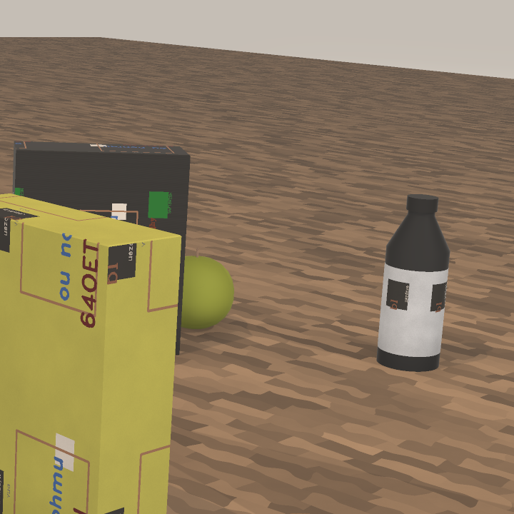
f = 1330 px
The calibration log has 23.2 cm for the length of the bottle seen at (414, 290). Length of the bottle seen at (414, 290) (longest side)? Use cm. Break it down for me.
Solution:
Actual span ~ 23.2 cm, as given
Answer: 23.2 cm
